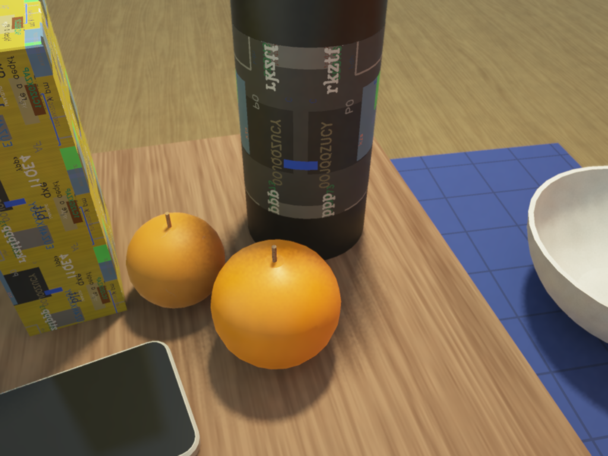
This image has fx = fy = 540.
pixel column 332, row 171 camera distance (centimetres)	33.4
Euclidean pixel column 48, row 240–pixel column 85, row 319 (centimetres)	6.7
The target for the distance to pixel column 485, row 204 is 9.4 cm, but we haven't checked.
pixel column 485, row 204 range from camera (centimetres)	43.5
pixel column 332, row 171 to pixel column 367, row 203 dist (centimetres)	10.4
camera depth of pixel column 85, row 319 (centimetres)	33.9
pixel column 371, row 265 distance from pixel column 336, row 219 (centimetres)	4.4
